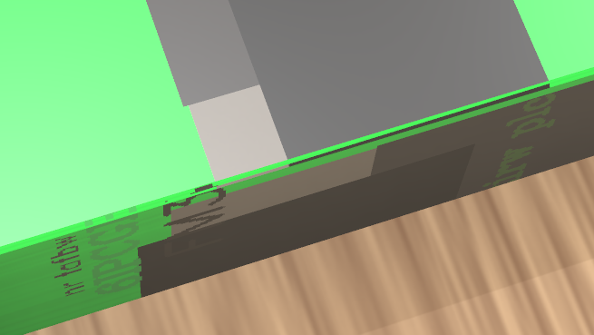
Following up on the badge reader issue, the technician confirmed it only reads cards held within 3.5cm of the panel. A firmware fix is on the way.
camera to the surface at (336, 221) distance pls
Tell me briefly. 28.9cm.
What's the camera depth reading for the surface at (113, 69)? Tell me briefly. Roughly 26.4cm.
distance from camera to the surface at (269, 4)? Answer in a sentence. It's about 26.9cm away.
